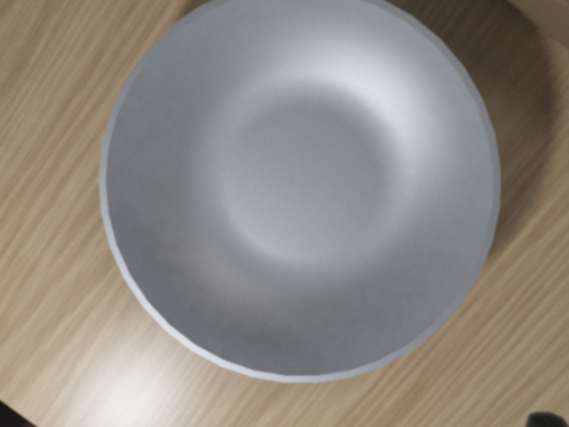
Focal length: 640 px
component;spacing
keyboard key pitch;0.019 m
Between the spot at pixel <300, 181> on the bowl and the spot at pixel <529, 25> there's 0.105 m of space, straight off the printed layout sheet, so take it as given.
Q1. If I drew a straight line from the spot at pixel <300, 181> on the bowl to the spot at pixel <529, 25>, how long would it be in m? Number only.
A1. 0.105

